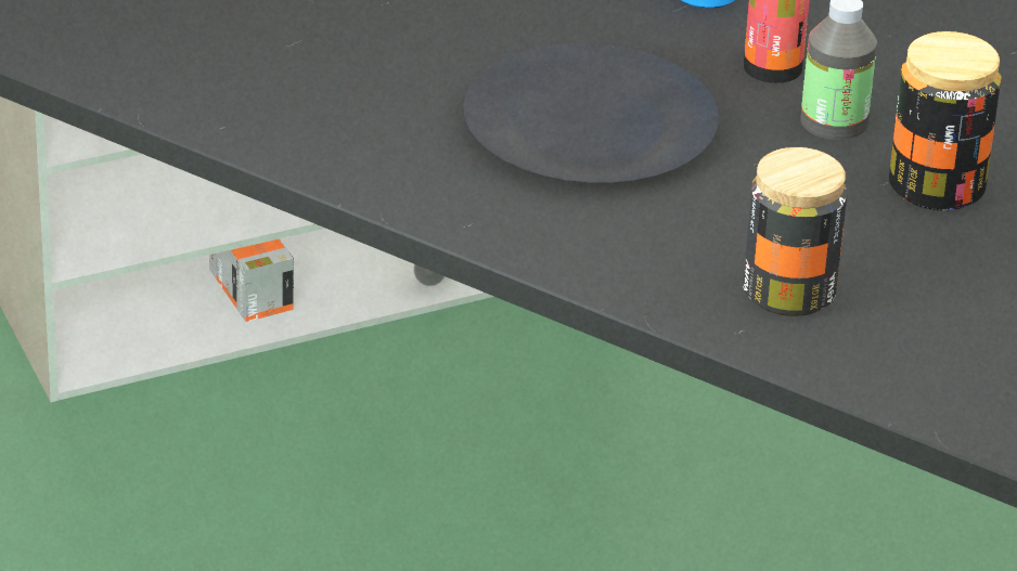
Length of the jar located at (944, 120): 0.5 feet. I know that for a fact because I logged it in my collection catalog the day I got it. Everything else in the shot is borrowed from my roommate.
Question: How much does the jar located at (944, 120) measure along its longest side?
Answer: 0.5 feet

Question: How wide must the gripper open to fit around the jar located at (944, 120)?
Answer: 0.3 feet

